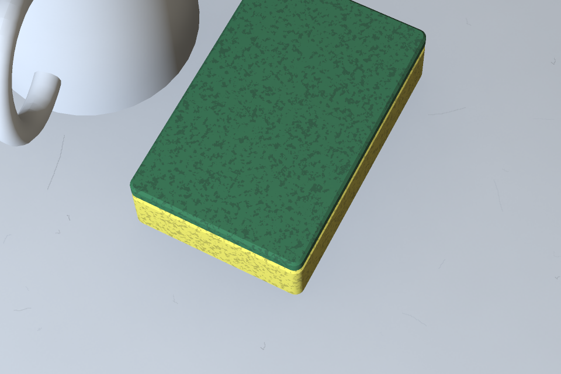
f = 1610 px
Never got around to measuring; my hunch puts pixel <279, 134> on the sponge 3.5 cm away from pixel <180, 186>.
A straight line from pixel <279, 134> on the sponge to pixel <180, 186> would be 3.9 cm long.
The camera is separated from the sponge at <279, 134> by 54.8 cm.
